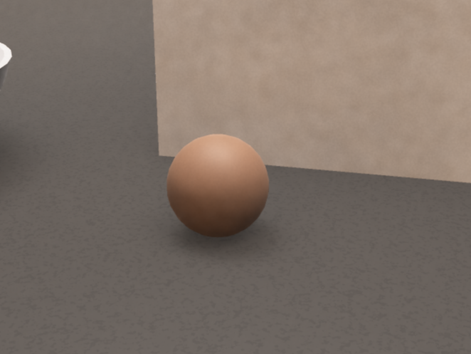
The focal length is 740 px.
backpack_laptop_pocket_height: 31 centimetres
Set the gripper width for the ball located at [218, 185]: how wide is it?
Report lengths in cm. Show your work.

Depth ≈ 25.6 cm
Endpoints: (166, 185), (268, 185)
Size in pixels = 268 - 166 = 102 px
Physical size = depth * size in pixels / focal length = 25.6 * 102 / 740 = 3.5 cm
